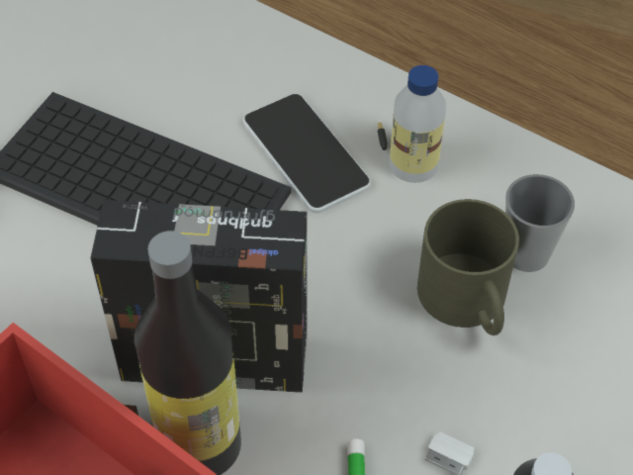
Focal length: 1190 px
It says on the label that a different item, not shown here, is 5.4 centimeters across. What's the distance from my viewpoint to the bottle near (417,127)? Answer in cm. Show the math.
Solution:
Real span ~ 5.1 cm
Opposite edges: (393, 121), (443, 126)
Span in pixels = sqrt((443 - 393)**2 + (126 - 121)**2) = 50 px
Distance from the camera = focal length * real span / span in pixels = 1190 * 5.1 / 50 = 121.4 cm
